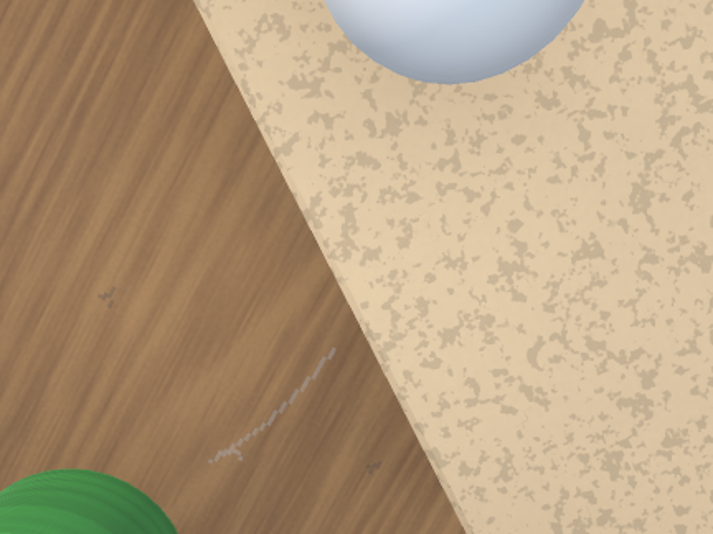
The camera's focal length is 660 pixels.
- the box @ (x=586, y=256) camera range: 7.1 centimeters
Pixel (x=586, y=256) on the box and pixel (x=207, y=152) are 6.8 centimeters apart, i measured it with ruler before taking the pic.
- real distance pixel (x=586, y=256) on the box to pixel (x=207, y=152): 6.8 centimeters
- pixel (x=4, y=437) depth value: 11.5 centimeters
